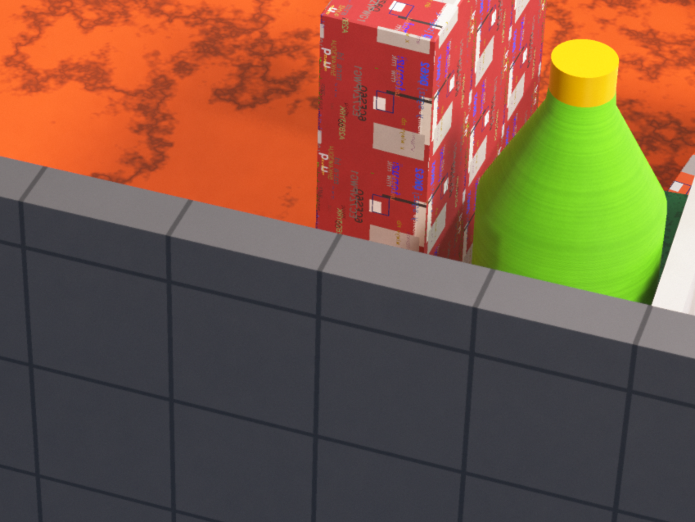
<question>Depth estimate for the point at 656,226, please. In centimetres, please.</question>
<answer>123.6cm.</answer>
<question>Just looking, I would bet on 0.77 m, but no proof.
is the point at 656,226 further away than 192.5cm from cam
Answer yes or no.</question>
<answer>No.</answer>
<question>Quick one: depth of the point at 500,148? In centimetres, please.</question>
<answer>141.7cm.</answer>
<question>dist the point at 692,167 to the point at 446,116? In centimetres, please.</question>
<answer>36.3cm.</answer>
